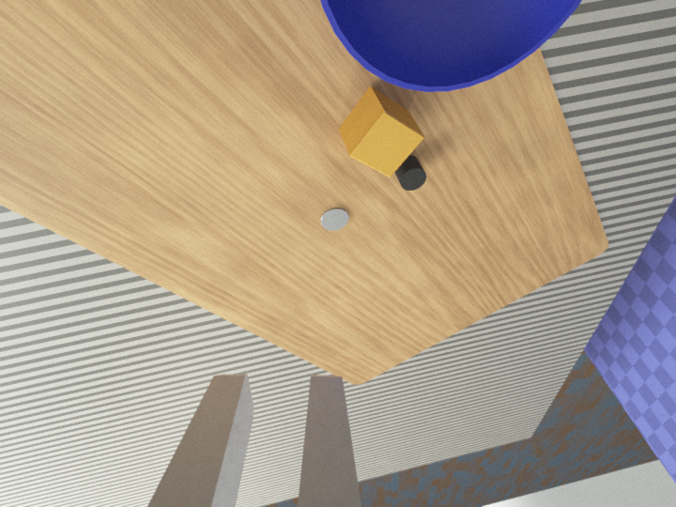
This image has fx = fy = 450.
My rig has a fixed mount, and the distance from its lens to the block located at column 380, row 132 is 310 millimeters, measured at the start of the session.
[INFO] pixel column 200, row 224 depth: 385 millimeters
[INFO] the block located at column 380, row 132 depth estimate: 310 millimeters
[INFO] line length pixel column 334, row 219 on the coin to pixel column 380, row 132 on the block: 117 millimeters
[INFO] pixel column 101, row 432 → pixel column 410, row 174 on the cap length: 537 millimeters
